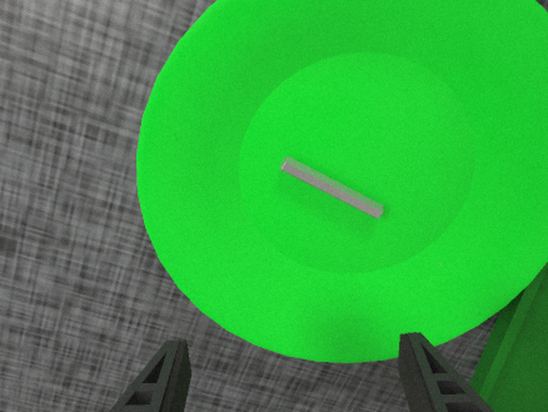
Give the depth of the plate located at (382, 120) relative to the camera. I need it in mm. 233 millimetres
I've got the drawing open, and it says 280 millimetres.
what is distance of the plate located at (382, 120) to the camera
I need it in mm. 280 millimetres
